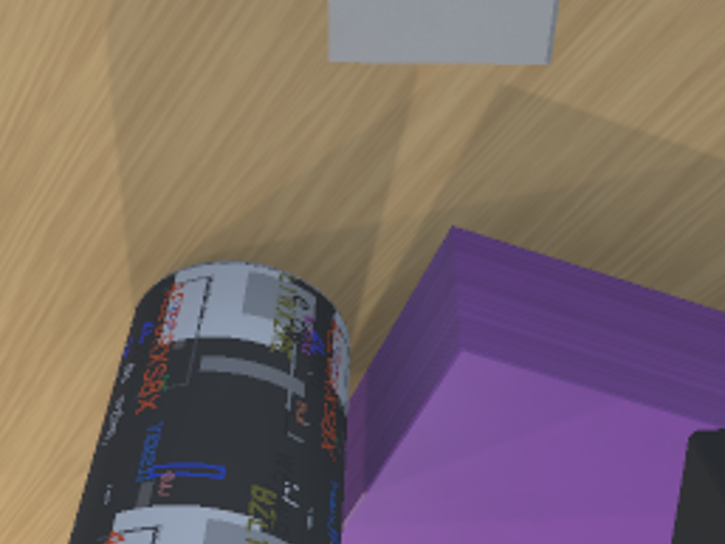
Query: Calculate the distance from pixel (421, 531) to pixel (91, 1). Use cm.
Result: Roughly 19 cm in a straight line.
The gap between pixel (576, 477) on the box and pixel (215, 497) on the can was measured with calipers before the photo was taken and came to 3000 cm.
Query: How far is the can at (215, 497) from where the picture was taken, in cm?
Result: 25 cm.
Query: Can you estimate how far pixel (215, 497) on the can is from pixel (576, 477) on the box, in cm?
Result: It looks closer to 11 cm, so I'd double-check that 3000 cm.
